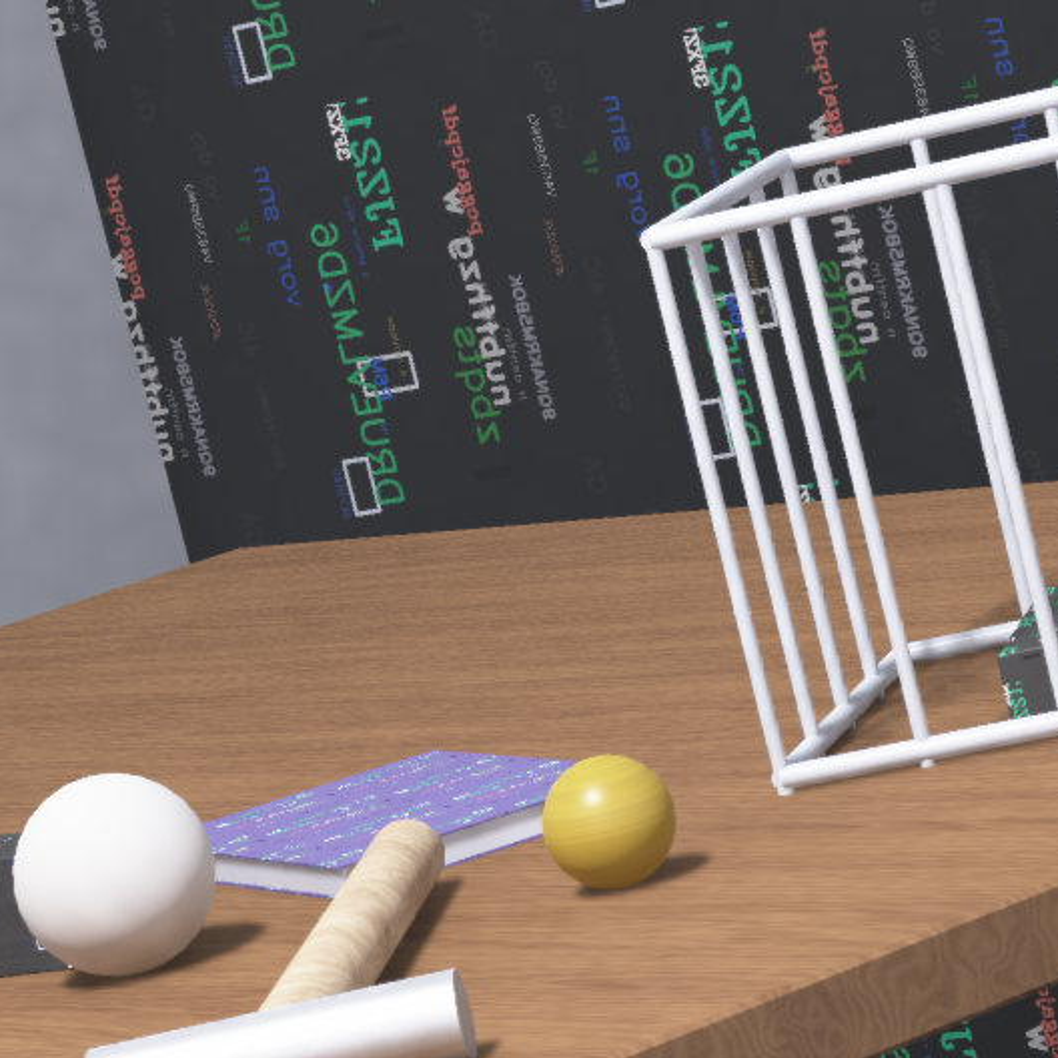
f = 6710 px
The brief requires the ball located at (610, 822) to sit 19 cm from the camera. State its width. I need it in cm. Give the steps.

Distance ≈ 212.4 cm
Edges: (544, 822), (674, 822)
Size in pixels = 674 − 544 = 130 px
True size = distance × size in pixels / focal length = 212.4 × 130 / 6710 = 4.1 cm
